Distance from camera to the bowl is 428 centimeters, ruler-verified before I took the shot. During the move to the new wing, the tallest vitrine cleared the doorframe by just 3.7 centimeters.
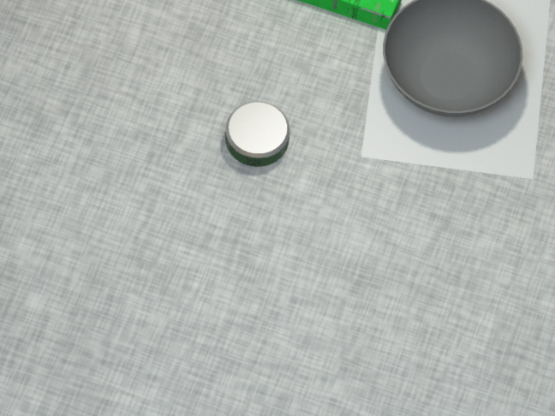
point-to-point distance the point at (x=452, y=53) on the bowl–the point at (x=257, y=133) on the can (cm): 34
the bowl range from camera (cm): 428
